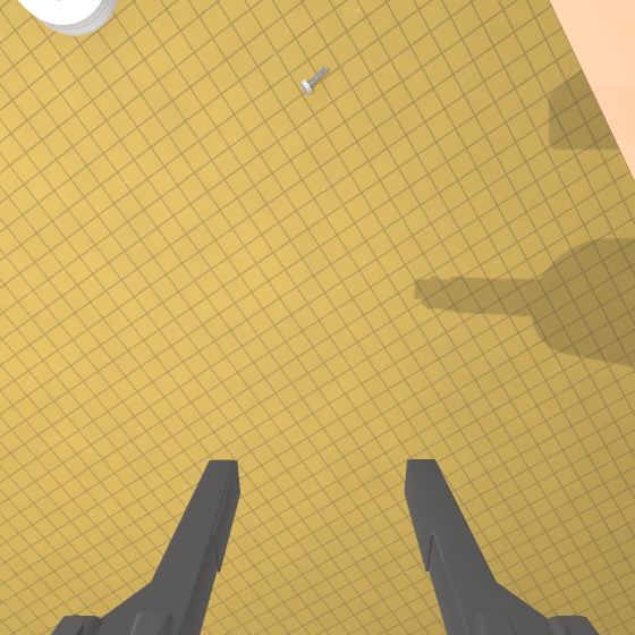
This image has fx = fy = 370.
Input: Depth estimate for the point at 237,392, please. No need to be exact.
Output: Approximately 16 inches.
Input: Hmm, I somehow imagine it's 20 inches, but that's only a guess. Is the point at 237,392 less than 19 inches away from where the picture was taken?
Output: Yes.
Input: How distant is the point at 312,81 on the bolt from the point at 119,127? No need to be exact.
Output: Approximately 8 inches.
